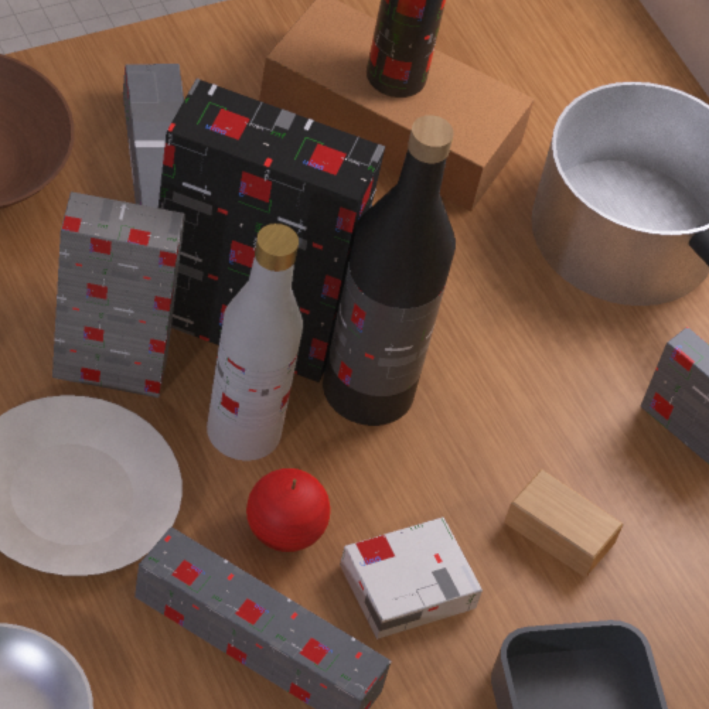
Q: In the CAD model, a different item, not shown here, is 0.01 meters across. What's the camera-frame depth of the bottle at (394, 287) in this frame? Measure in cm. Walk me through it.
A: True size ~ 7.4 cm
Opposite edges: (349, 259), (446, 280)
Size in the image = sqrt((446 - 349)**2 + (280 - 259)**2) = 99 px
Focal length ~ 2310 px
Distance from the camera = focal length * true size / size in the image = 2310 * 7.4 / 99 = 172.7 cm
